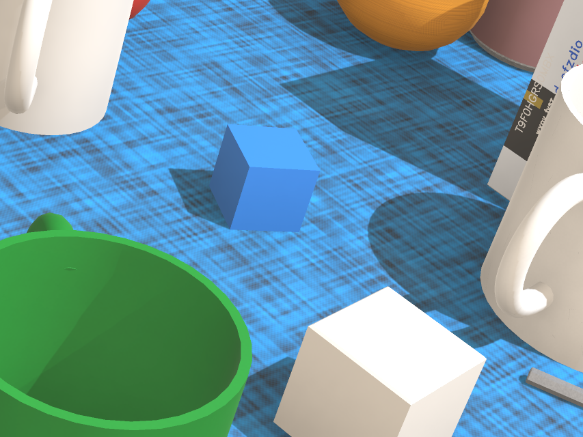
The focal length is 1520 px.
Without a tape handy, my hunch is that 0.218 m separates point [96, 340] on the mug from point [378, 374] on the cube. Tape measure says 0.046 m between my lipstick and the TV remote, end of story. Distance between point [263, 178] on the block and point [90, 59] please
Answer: 0.085 m
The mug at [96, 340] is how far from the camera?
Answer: 0.44 m
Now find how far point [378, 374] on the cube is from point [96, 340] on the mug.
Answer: 0.088 m
